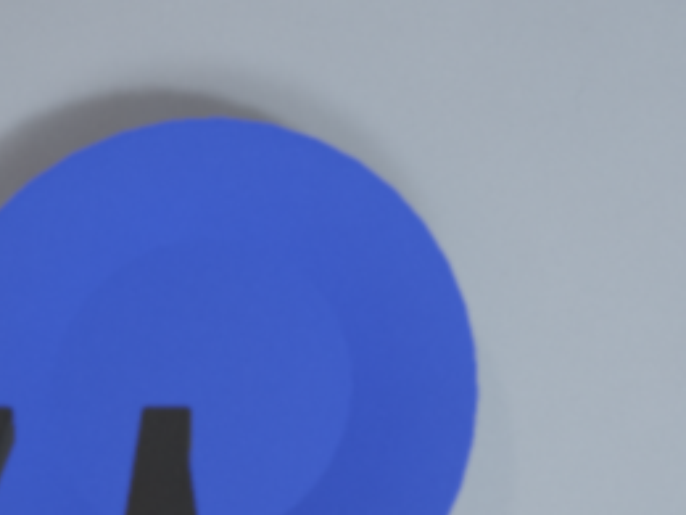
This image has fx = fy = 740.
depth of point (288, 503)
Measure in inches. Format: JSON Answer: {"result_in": 10.1}
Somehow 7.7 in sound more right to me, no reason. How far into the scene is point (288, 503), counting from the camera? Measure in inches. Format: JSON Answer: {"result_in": 10.1}
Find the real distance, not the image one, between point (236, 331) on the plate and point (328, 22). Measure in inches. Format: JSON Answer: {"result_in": 4.3}
